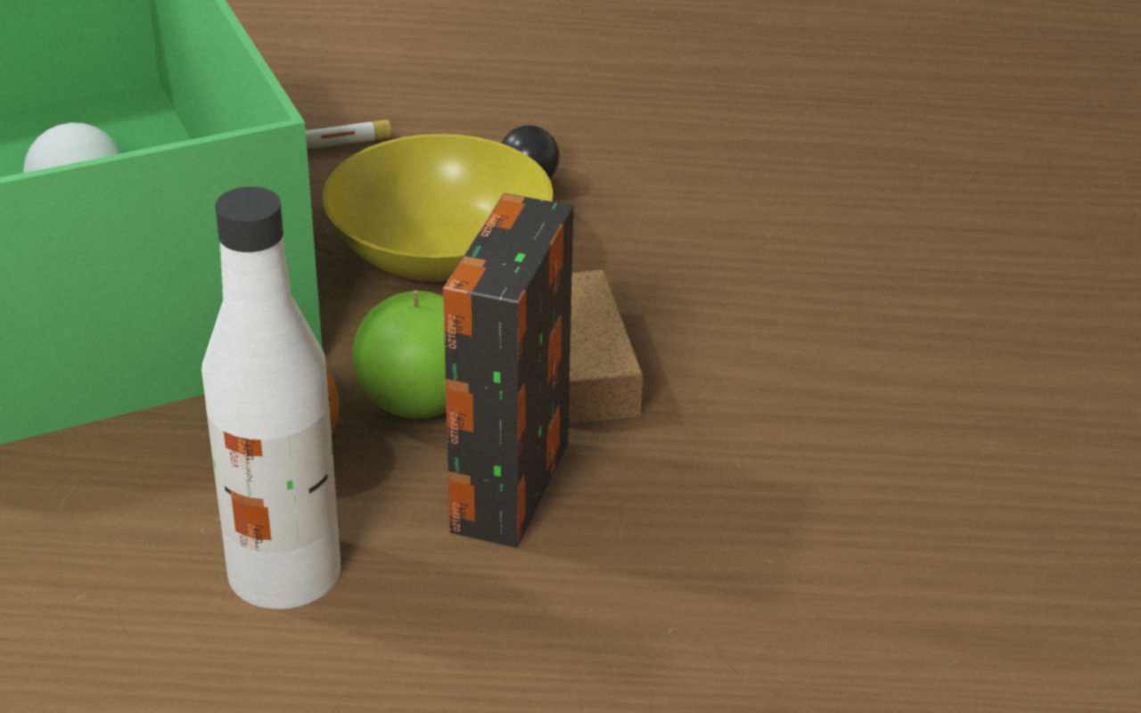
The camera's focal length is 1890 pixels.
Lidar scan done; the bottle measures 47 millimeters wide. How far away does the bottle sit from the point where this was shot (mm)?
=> 733
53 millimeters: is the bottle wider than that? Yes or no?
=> No
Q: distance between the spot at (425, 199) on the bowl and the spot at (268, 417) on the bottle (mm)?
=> 324
